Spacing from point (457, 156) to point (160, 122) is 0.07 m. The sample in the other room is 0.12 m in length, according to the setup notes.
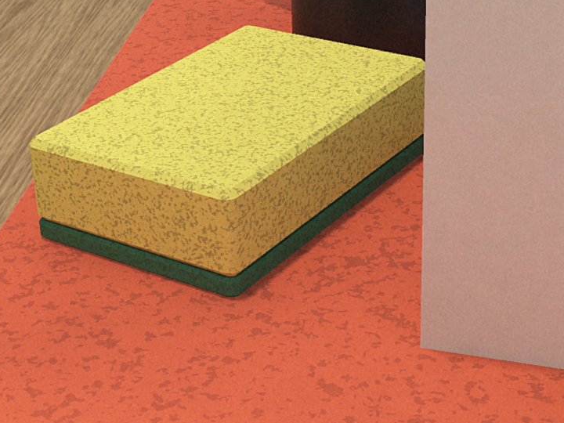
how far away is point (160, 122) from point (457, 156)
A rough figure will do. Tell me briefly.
0.07 m

